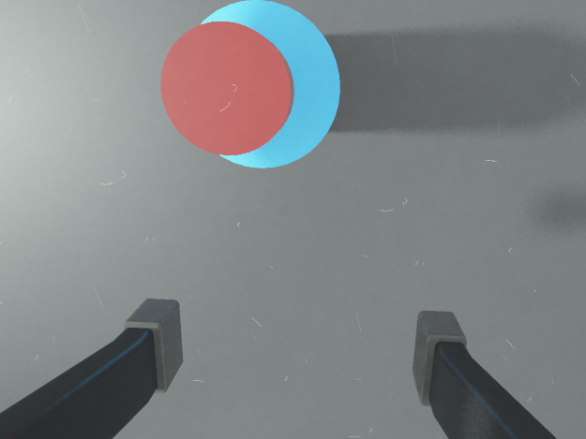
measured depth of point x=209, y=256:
31.2 centimeters
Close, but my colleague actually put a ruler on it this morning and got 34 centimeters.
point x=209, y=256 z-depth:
34 centimeters
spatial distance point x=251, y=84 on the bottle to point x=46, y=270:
30.2 centimeters
